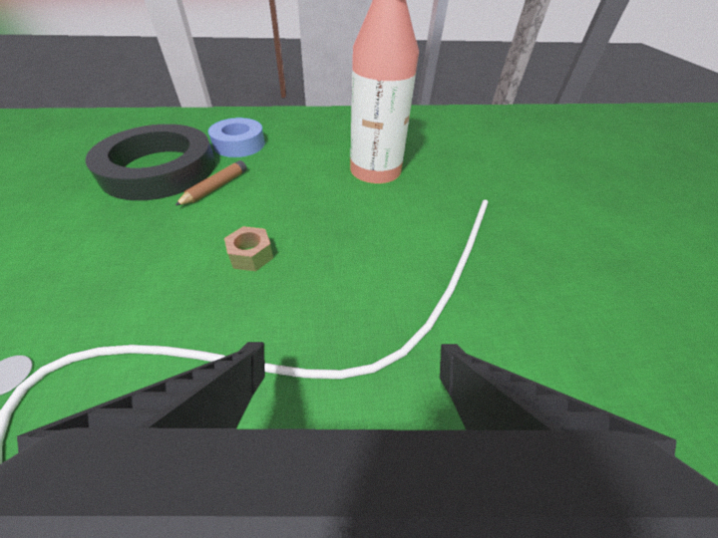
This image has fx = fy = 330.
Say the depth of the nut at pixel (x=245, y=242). approx. 10.6 inches
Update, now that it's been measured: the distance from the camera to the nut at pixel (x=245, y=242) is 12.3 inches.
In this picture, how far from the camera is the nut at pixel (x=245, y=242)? 12.3 inches
